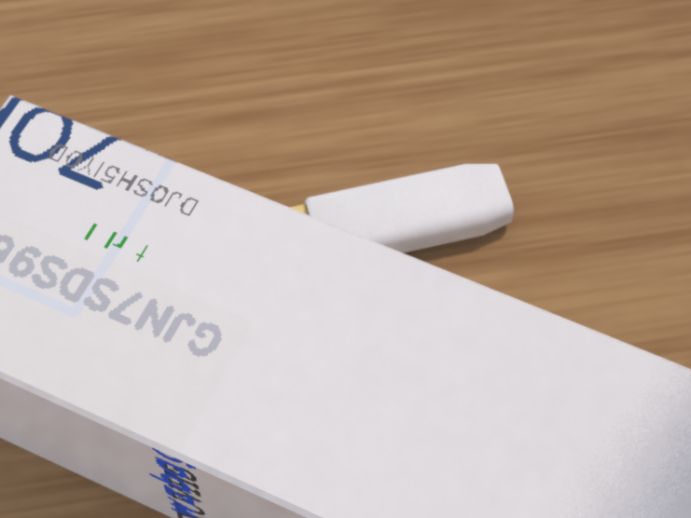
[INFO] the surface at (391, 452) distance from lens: 20.2 centimeters.
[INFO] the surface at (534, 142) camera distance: 27.4 centimeters.
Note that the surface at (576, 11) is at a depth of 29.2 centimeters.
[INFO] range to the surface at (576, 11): 29.2 centimeters.
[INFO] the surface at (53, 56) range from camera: 28.4 centimeters.
